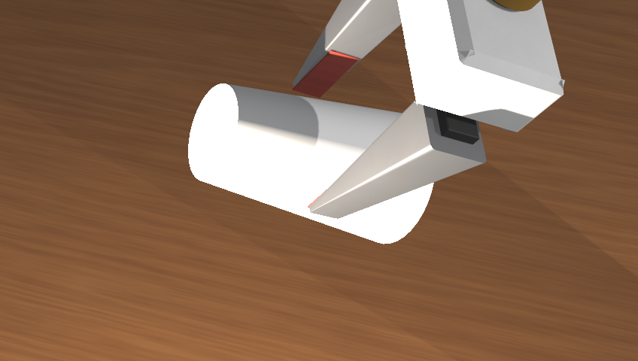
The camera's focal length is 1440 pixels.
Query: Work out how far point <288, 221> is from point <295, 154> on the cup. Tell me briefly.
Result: approx 55.5cm
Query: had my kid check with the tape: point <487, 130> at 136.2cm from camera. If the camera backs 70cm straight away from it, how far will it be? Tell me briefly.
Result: It works out to 206.2cm.
